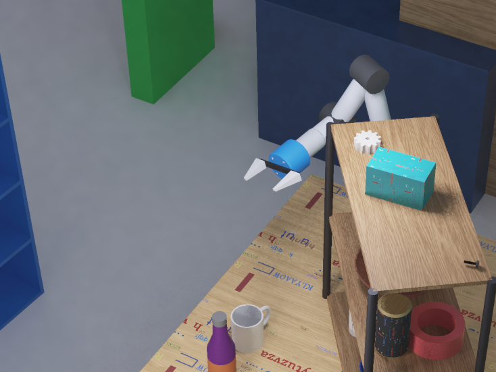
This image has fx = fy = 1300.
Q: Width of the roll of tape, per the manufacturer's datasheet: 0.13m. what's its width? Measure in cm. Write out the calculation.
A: Physical span = 13.0 cm (your figure)
Answer: 13.0 cm
